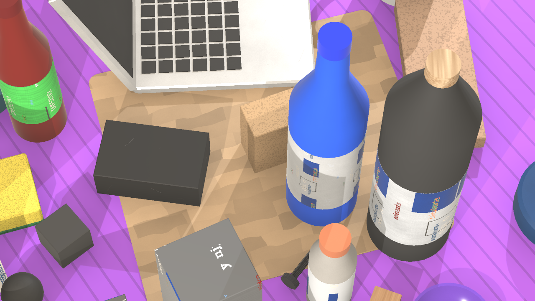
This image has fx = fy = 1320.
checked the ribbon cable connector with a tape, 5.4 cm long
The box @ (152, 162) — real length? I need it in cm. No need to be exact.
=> Roughly 11 cm
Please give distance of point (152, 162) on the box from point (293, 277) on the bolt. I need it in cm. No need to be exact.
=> Roughly 19 cm
